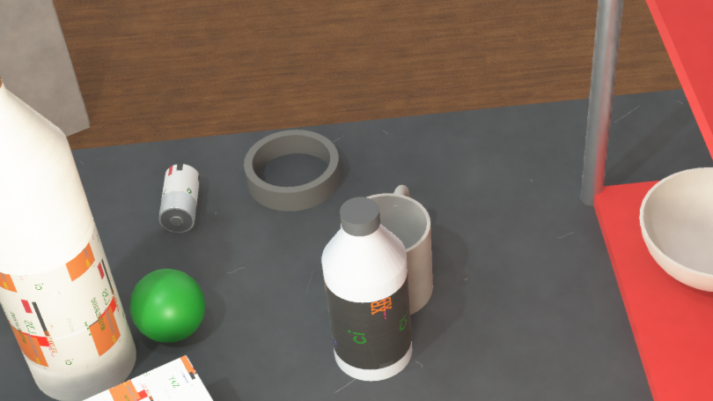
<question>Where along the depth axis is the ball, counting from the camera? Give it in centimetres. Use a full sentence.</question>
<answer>The range from the camera to the ball is 100.1 cm.</answer>
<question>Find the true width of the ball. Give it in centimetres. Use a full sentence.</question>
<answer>The ball has a width of 6.1 cm.</answer>
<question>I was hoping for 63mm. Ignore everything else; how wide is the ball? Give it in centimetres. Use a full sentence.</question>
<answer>Measured across, the ball comes to 6.1 cm.</answer>
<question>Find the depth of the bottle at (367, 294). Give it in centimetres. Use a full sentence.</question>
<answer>The distance between the lens and the bottle at (367, 294) is 93.1 cm.</answer>
